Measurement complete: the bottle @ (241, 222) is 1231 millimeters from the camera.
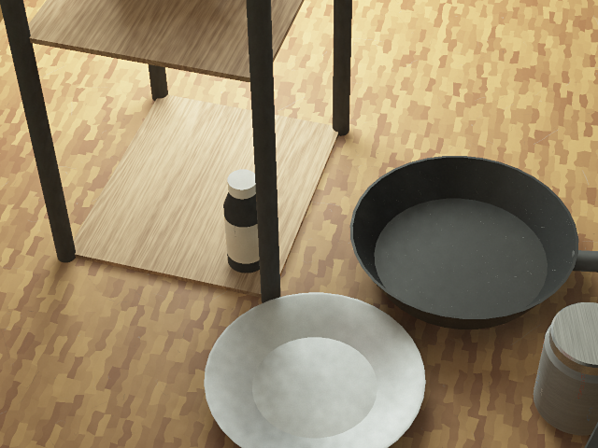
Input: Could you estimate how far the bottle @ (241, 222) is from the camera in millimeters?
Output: 1231 millimeters.
